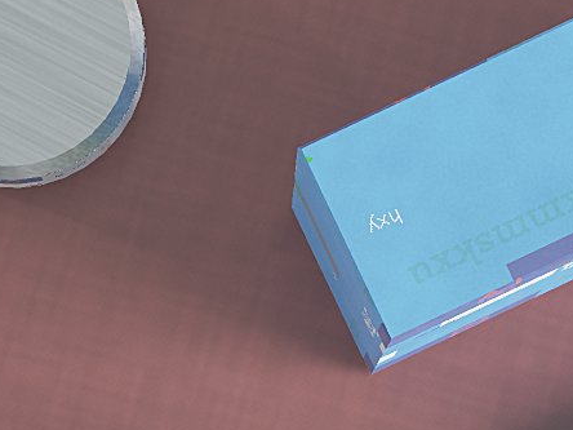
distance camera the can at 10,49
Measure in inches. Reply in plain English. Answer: 53.1 inches.
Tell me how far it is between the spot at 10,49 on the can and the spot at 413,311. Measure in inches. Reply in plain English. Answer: approx 8.7 inches
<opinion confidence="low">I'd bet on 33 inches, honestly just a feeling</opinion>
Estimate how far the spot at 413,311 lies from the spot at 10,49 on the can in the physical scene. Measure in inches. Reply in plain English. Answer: About 8.7 inches, straight-line.
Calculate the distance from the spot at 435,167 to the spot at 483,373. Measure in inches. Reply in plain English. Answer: Looks like 8 inches.
